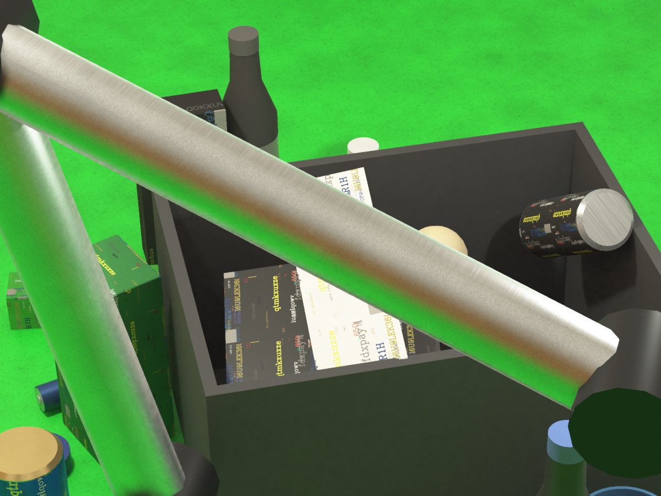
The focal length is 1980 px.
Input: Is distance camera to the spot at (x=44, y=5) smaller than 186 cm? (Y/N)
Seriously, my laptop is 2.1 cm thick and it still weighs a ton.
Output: N
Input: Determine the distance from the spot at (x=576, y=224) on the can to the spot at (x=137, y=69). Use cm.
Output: 82 cm
